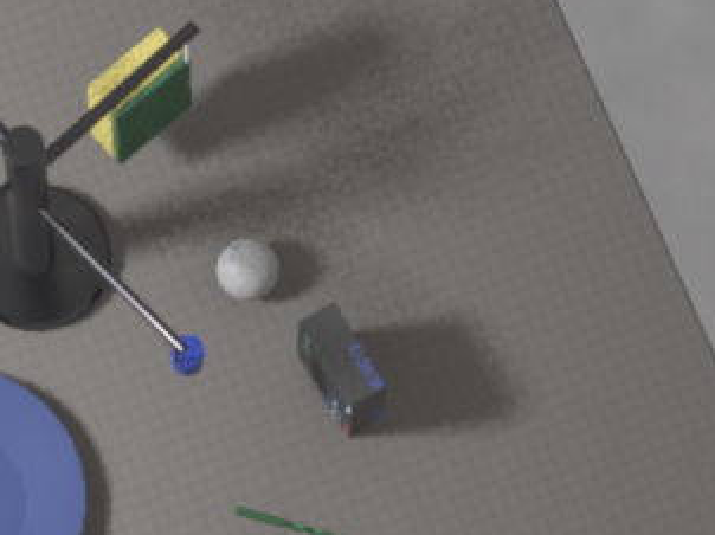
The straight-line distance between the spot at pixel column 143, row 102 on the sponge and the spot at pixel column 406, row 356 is 0.9 ft.
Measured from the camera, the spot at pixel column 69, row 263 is 11.3 ft away.
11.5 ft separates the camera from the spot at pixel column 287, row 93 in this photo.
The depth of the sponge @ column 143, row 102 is 11 ft.
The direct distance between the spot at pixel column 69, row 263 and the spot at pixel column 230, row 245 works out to 0.4 ft.
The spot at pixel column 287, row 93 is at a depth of 11.5 ft.
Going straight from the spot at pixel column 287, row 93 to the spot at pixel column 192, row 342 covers 0.9 ft.
